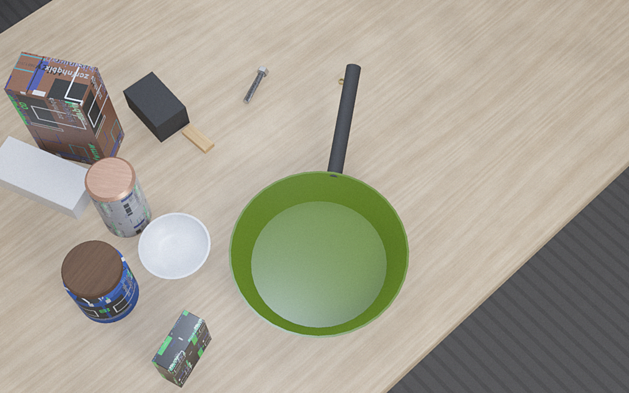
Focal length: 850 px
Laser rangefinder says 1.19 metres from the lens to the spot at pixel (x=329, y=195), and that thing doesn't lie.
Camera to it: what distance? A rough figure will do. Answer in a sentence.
The spot at pixel (x=329, y=195) sits 1.19 metres from the camera.
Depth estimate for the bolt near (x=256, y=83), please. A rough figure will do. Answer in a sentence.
Seen from the camera, the bolt near (x=256, y=83) lies at a depth of 1.28 metres.
